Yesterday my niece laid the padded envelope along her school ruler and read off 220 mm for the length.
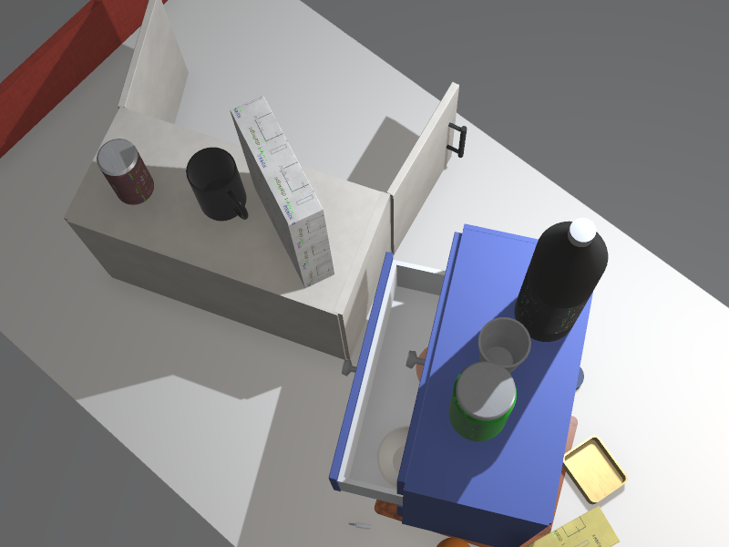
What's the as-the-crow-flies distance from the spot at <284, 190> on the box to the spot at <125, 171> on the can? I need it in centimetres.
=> ~32.7 centimeters
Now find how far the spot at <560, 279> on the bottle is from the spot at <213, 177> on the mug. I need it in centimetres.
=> ~71.5 centimeters
